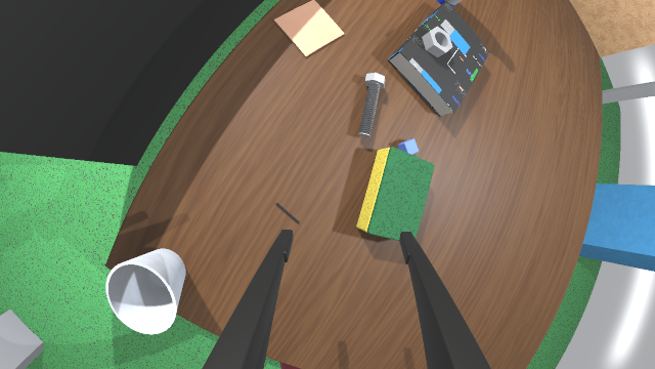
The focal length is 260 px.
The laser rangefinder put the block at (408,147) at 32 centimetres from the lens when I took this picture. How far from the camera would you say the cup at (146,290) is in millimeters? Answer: 228 millimeters
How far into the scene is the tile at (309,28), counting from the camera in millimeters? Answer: 295 millimeters
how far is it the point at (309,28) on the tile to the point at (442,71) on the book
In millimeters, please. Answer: 188 millimeters
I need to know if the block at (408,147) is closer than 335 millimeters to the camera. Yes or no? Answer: yes
